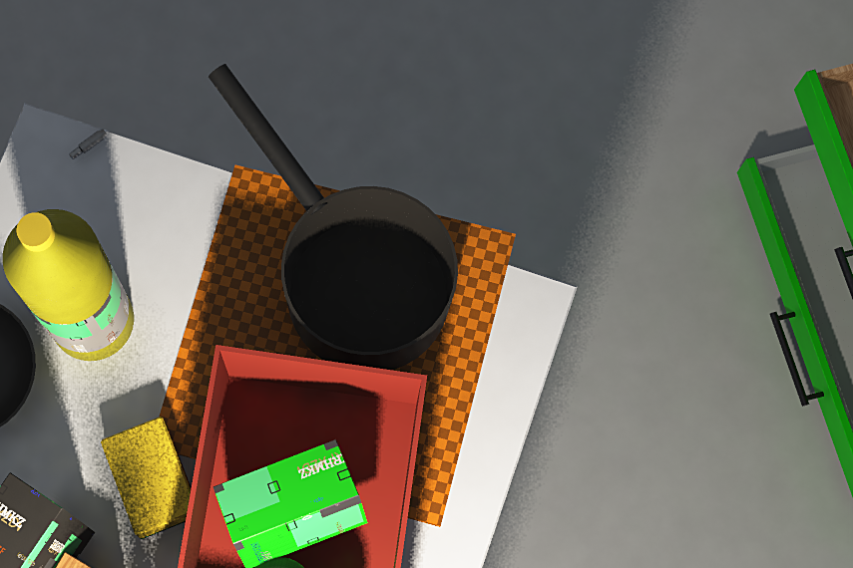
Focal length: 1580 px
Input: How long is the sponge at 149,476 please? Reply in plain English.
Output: The true length of the sponge at 149,476, not its pixel size, is 11 centimetres.
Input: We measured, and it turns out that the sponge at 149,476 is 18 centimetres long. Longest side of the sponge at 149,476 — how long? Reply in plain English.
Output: Along its longest axis, the sponge at 149,476 measures 18 centimetres.
